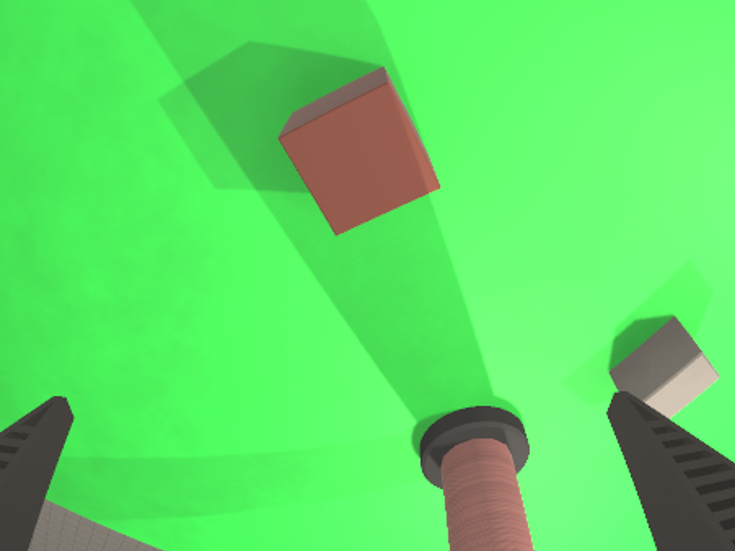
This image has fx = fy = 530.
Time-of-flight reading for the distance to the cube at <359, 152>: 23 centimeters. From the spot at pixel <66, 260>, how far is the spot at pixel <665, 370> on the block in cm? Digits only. 41.2
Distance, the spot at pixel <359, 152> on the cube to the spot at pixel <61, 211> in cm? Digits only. 20.4
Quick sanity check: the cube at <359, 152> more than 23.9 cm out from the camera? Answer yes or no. no
